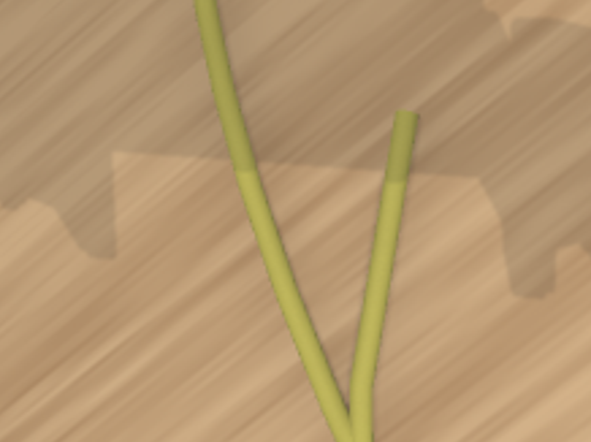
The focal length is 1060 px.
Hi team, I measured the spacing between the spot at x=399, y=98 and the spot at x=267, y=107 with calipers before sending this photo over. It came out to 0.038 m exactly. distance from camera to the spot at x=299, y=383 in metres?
0.284 m.
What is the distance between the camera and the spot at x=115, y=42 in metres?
0.318 m.
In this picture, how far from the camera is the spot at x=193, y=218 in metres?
0.301 m.
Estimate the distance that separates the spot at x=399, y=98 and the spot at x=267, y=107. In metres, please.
0.038 m.
